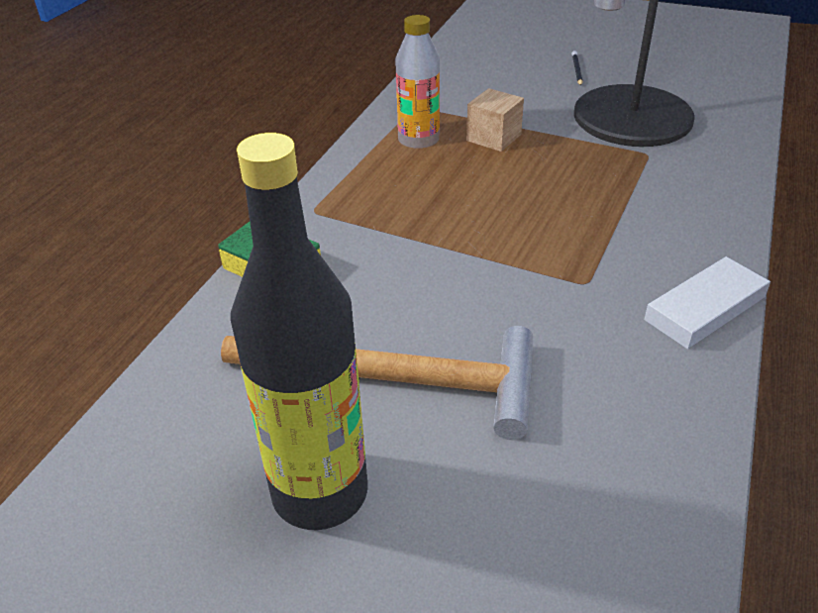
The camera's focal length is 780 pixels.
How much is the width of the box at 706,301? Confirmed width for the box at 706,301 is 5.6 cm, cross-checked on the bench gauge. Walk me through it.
Real size = 5.6 cm (as stated)
So the width is 5.6 cm.
